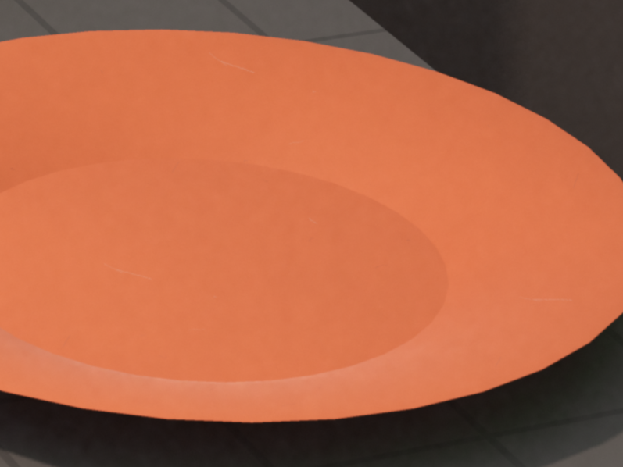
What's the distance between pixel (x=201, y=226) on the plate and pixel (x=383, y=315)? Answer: Roughly 47 mm.
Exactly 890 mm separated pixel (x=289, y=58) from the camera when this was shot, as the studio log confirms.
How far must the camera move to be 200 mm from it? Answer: 690 mm.
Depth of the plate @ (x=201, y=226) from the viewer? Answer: Roughly 844 mm.
